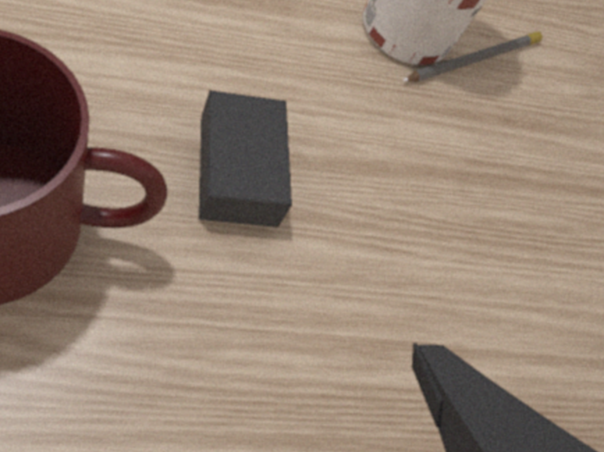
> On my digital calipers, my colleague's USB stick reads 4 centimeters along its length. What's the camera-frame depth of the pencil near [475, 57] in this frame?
Roughly 47.5 centimeters
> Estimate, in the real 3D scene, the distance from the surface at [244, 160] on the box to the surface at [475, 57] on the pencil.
Roughly 20.9 centimeters
